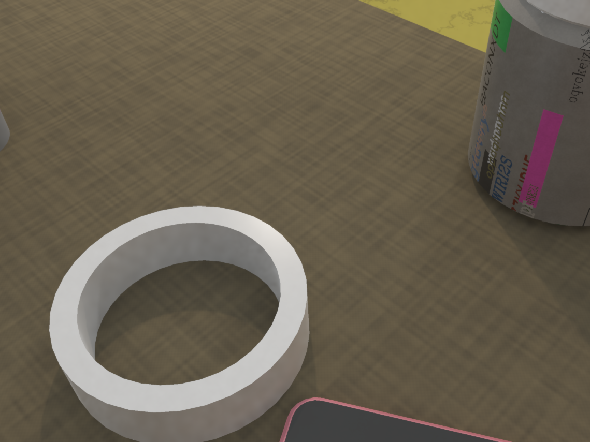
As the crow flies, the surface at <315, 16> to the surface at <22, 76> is 19.1 centimeters.
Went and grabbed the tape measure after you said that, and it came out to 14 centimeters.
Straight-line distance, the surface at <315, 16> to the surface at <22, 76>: 14 centimeters.
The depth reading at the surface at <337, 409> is 16.7 centimeters.
